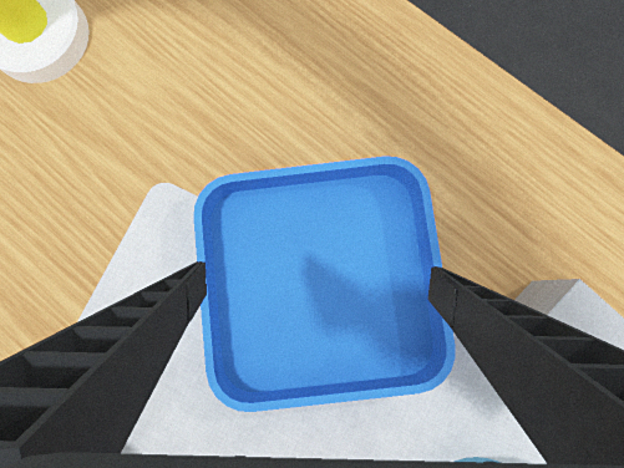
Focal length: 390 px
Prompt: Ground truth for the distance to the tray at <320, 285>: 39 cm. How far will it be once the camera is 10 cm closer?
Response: 29 cm

